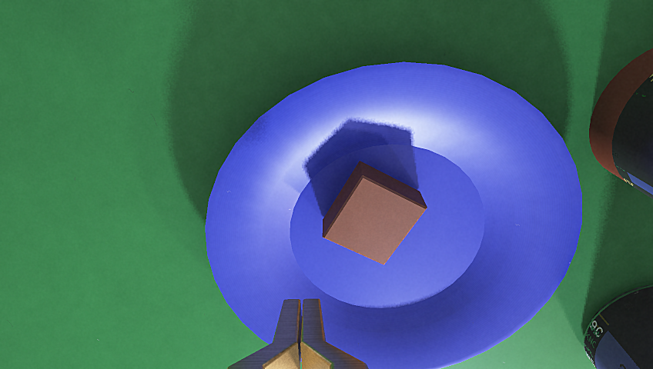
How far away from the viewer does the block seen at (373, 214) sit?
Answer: Estimated at 160 mm.
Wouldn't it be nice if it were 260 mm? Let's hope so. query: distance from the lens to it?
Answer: Its depth is about 160 mm.
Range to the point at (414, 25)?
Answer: It's about 147 mm away.
